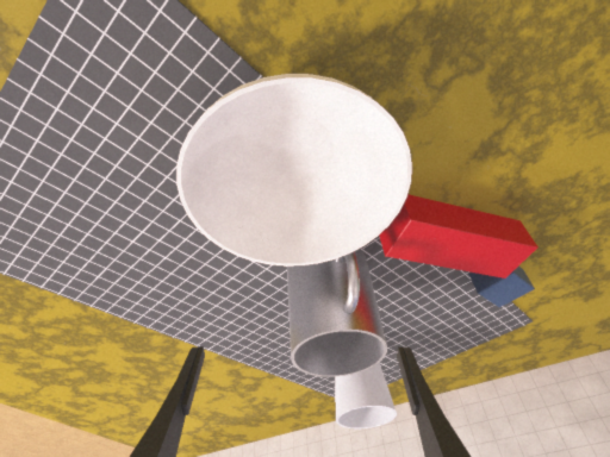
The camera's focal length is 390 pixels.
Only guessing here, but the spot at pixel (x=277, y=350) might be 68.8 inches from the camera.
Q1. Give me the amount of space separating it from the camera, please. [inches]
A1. 22.5

